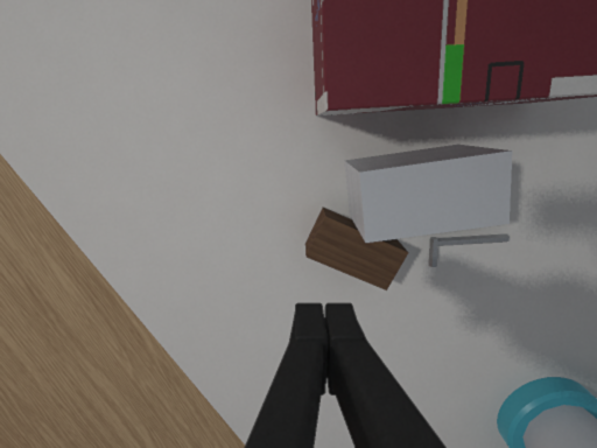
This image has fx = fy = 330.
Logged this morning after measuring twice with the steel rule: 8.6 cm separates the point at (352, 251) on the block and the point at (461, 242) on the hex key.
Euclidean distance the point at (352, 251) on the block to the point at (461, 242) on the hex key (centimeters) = 8.6
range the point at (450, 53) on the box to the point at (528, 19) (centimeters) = 3.2
